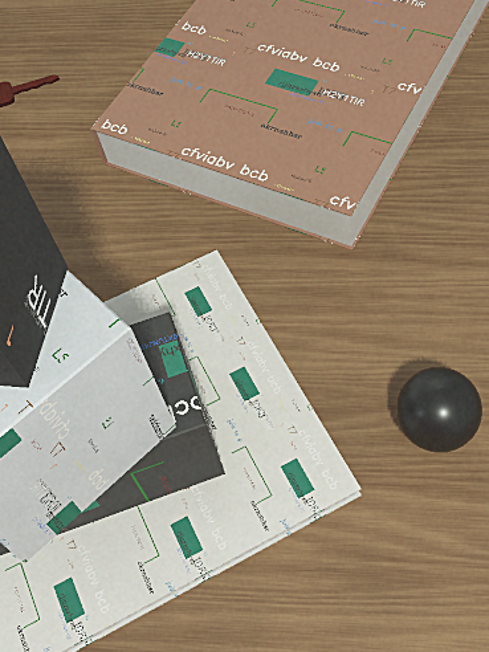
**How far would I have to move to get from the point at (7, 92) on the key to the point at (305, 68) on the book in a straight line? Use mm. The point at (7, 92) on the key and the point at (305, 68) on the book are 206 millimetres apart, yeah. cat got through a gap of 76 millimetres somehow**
206

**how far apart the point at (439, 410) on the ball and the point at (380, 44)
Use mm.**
251

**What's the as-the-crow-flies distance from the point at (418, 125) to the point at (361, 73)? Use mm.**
48

